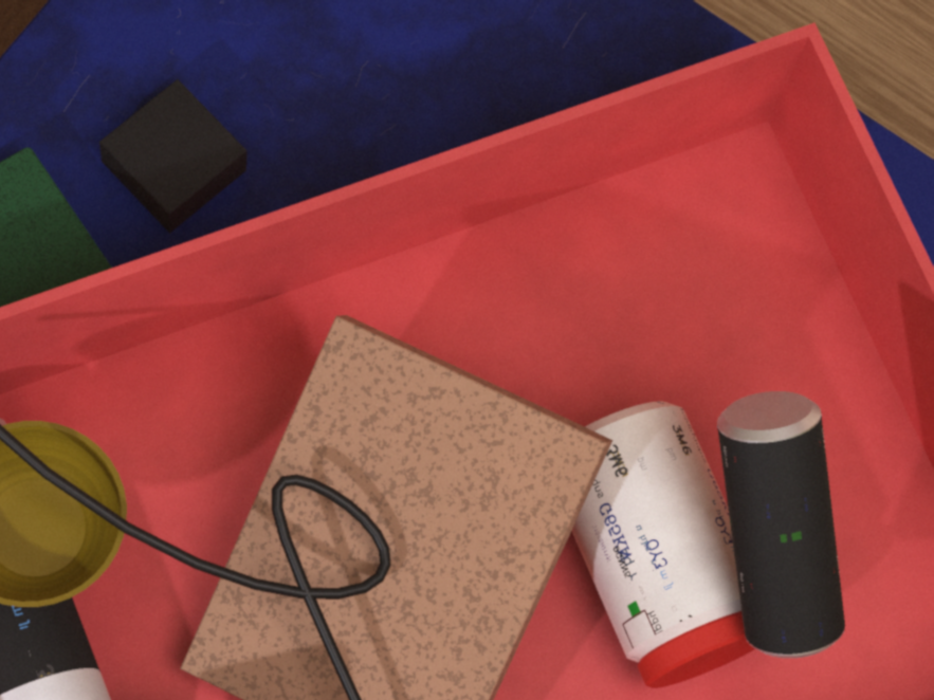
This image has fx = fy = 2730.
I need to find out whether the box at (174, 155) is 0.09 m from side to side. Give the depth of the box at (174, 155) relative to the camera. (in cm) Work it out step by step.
Actual size ~ 6.6 cm
Opposite edges: (132, 194), (214, 116)
Size in the image = sqrt((214 - 132)**2 + (194 - 116)**2) = 113 px
Distance = focal length * actual size / size in the image = 2730 * 6.6 / 113 = 159.5 cm
